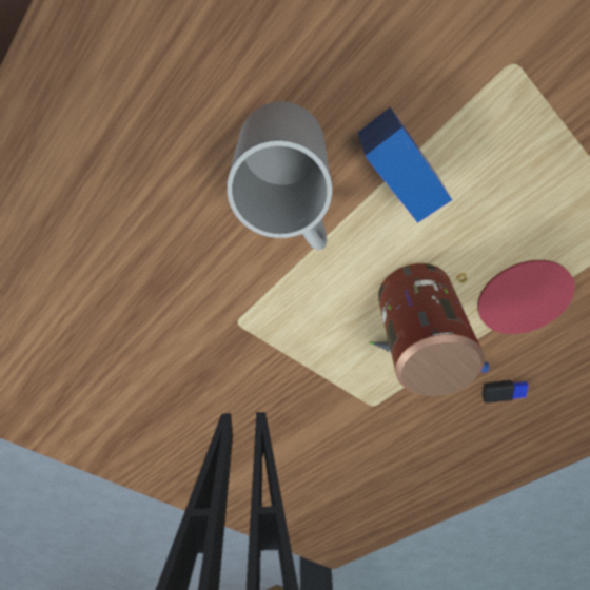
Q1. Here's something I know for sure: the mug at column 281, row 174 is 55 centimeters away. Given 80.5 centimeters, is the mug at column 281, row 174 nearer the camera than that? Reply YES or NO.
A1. YES

